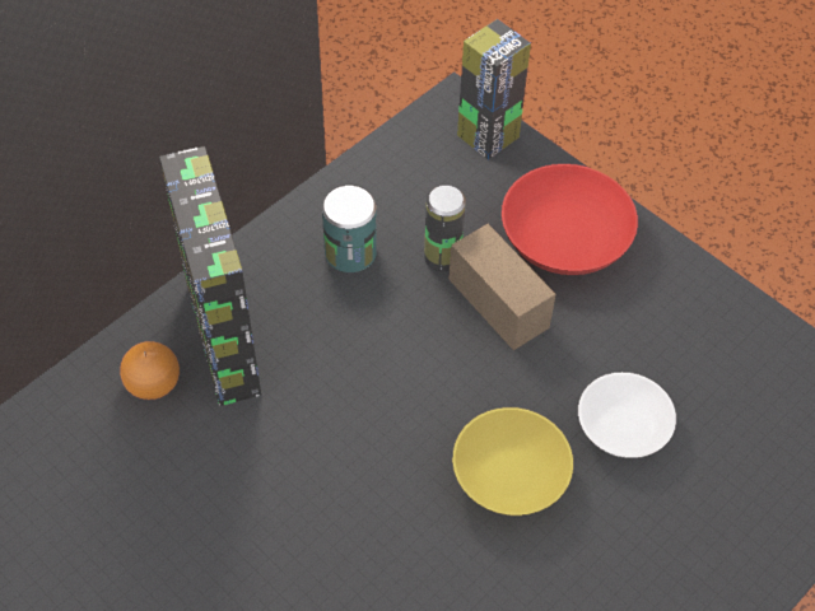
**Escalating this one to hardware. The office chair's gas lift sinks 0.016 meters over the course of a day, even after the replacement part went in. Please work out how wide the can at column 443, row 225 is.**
0.05 meters

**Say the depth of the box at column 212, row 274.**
1.49 meters

